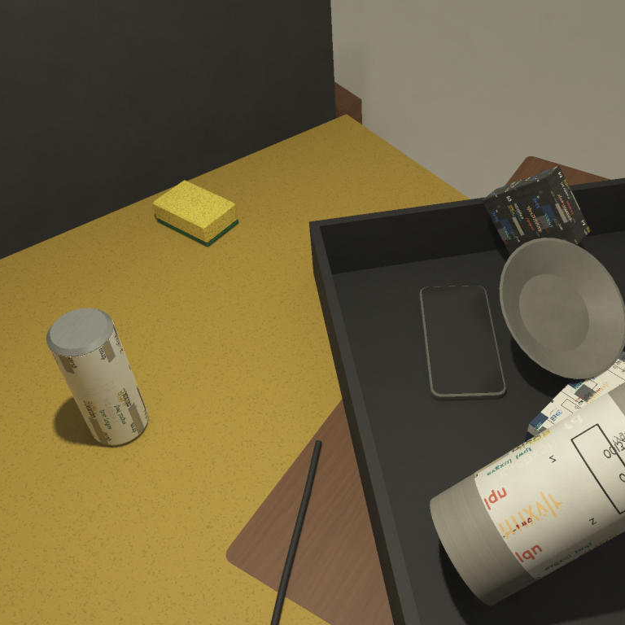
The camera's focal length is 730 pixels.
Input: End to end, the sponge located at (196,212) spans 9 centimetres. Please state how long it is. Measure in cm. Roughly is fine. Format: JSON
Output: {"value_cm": 9}
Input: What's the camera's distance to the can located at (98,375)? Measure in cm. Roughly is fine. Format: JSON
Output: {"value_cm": 58}
